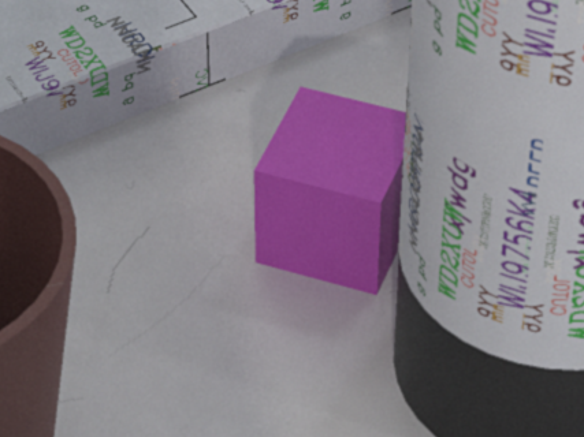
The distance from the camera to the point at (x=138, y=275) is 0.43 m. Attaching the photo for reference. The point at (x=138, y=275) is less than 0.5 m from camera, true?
Yes.

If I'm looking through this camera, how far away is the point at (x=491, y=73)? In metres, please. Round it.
0.34 m.

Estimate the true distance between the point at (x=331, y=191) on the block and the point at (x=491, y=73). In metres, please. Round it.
0.08 m.

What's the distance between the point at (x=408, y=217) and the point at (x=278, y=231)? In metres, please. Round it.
0.05 m.

